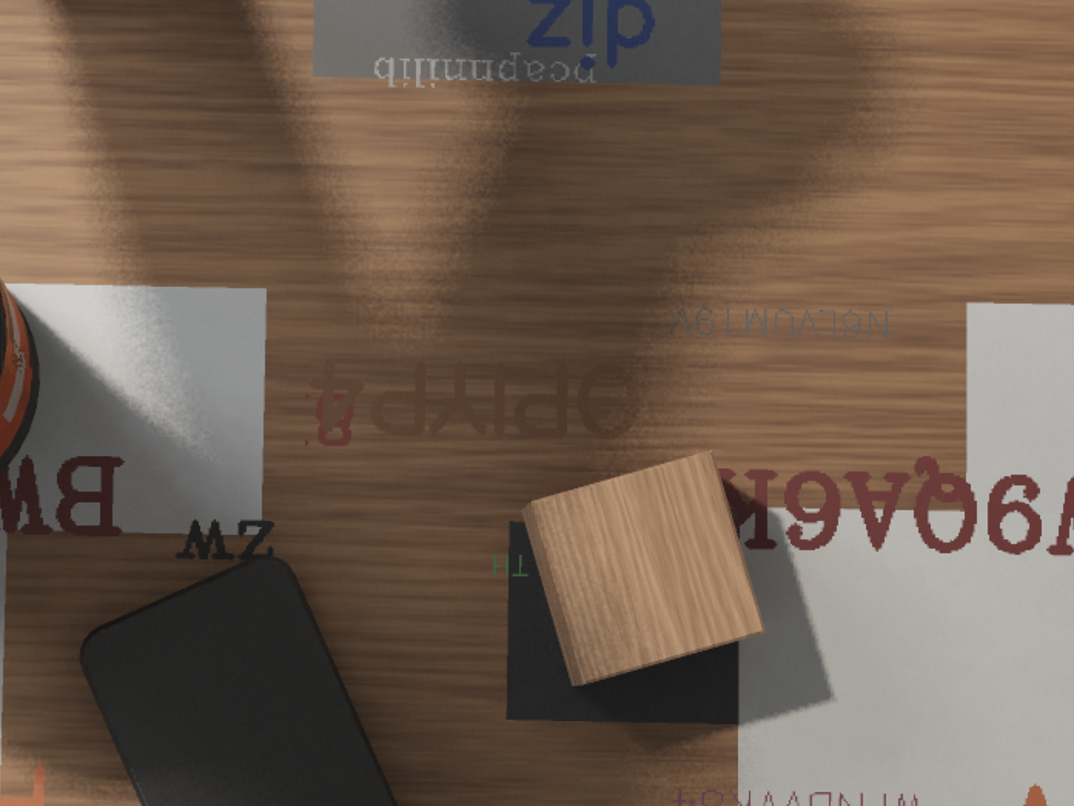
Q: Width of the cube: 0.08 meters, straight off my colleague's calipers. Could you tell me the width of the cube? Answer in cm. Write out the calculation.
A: Physical span = 8.0 cm, as given
Answer: 8.0 cm
